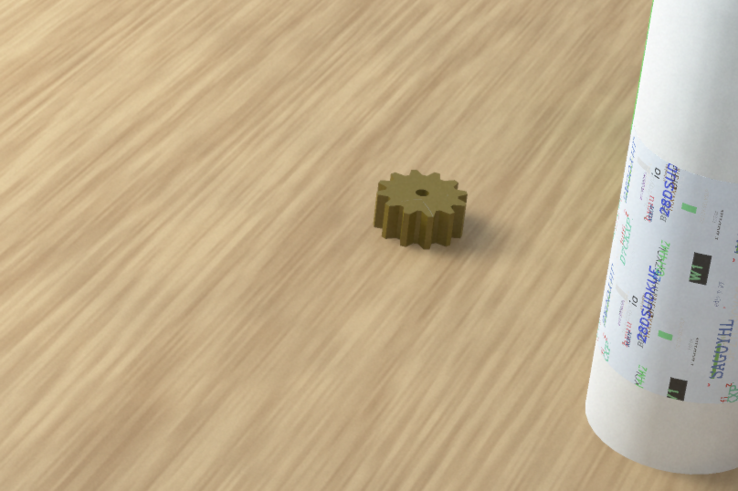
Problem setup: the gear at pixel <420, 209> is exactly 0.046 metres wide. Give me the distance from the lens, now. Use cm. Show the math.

Physical span ≈ 4.6 cm (from the question)
Edge pixels: (376, 204), (464, 215)
Span in pixels = √((464 − 376)² + (215 − 204)²) = 89 px
Focal length ≈ 2340 px
Depth = focal length × physical span / span in pixels = 2340 × 4.6 / 89 = 120.9 cm
